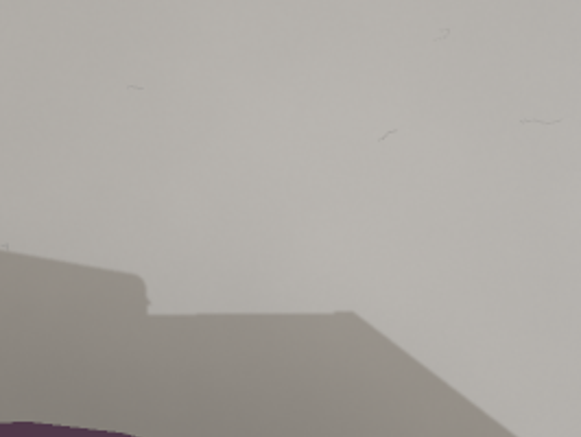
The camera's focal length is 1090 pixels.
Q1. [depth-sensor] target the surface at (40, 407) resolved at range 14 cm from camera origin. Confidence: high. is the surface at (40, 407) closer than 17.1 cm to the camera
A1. Yep

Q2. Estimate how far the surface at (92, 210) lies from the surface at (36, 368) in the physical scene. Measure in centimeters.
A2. 2.2

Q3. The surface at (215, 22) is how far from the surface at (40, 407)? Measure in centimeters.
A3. 5.3

